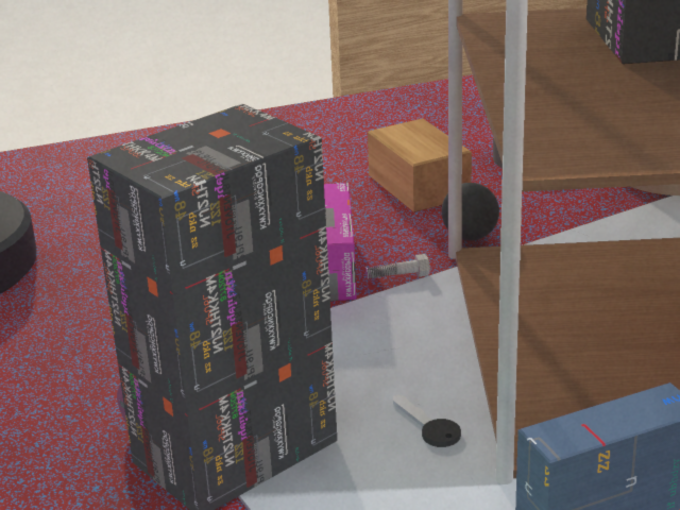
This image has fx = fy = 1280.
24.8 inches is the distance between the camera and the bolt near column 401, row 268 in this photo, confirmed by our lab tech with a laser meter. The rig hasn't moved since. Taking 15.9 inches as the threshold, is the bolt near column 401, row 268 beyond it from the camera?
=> Yes
